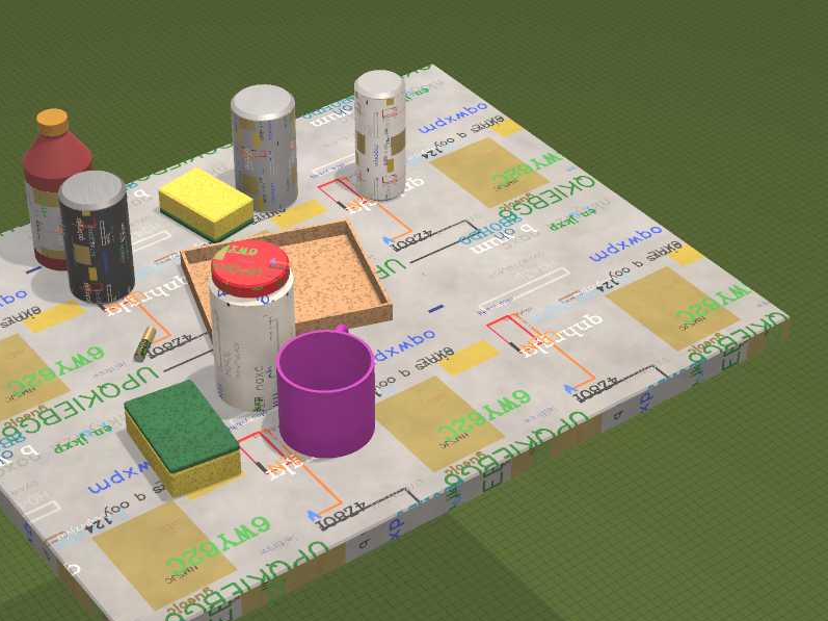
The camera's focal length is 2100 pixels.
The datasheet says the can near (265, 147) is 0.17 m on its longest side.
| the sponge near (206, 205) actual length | 0.12 m |
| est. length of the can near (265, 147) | 0.17 m |
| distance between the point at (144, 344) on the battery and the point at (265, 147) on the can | 0.33 m |
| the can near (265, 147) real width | 0.08 m |
